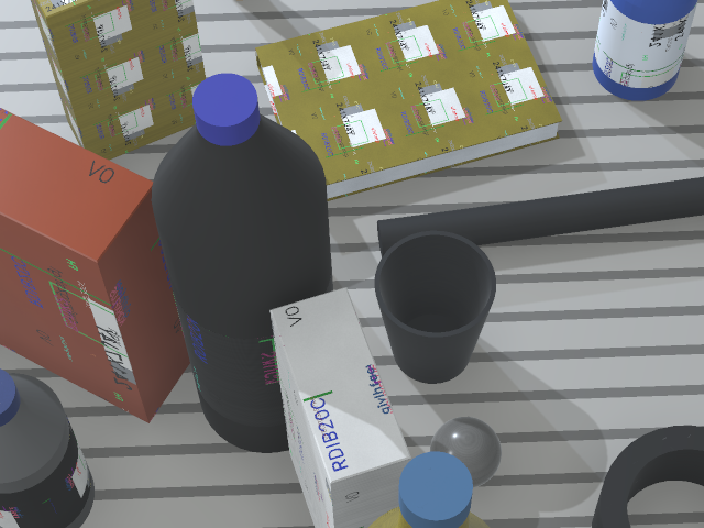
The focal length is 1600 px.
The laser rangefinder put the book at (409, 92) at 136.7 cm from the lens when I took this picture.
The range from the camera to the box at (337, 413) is 99 cm.
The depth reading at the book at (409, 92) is 136.7 cm.
